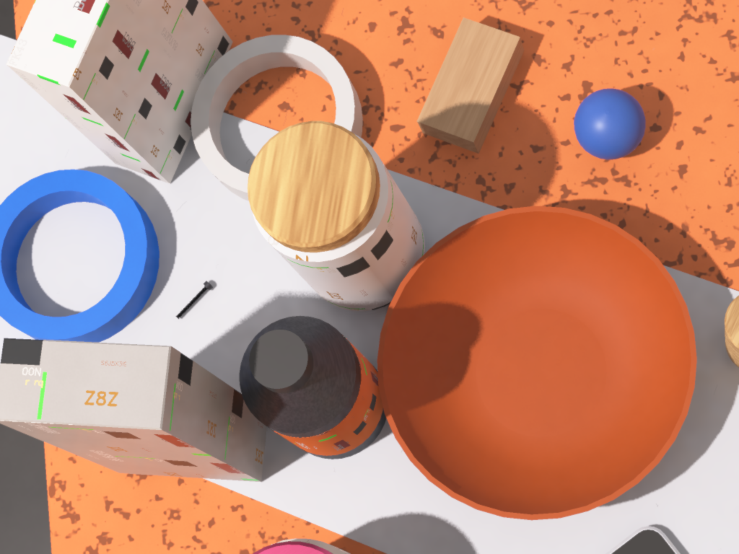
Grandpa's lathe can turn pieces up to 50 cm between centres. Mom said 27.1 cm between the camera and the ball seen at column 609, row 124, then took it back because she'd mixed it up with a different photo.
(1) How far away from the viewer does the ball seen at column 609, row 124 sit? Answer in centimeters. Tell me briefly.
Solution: Depth: 99.4 centimetres.
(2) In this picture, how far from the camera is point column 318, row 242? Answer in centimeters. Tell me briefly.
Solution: Somewhere near 90.1 centimetres.
